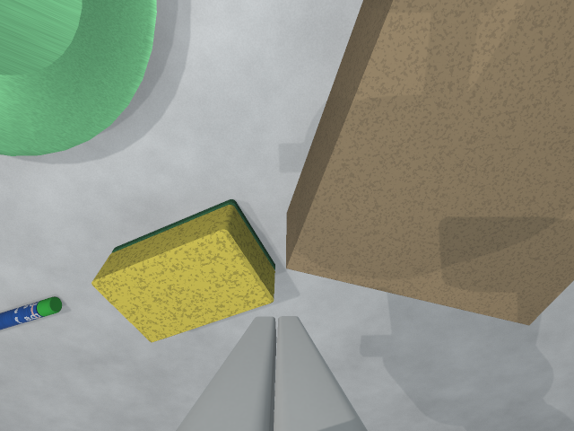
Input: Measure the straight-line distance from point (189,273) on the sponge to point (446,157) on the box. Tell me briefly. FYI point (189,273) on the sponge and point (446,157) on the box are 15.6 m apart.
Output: That 15.6 m doesn't fit this picture. I'd estimate 15.6 cm.
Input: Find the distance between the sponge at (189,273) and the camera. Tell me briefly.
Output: Maybe 21.9 cm.
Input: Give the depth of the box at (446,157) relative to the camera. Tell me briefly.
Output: About 15.7 cm from the camera.
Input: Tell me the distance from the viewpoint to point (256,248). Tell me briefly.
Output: It's about 23.7 cm away.
